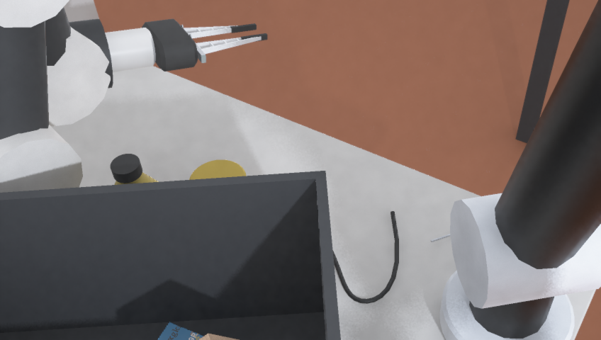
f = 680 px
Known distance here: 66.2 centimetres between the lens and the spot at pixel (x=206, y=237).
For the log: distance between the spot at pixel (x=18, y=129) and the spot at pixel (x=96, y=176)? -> It comes to 29 centimetres.
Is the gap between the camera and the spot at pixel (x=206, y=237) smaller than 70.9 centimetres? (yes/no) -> Yes
